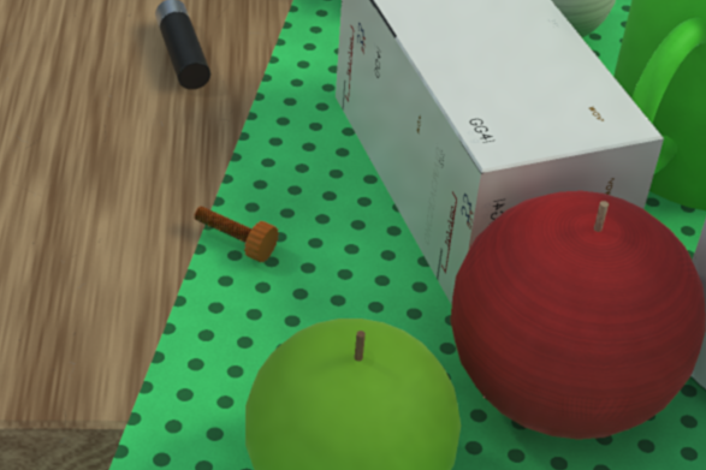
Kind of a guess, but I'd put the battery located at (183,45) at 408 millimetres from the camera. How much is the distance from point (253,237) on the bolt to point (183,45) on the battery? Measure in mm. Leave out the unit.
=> 122
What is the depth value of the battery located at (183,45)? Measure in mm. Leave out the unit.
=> 570
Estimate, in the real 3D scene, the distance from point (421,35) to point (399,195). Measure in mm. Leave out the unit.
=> 64
